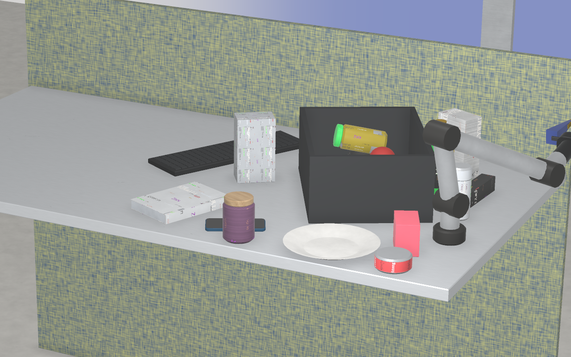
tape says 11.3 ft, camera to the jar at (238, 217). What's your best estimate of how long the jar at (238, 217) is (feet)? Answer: It's 0.4 ft long.
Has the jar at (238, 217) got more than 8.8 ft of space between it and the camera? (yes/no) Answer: Yes.
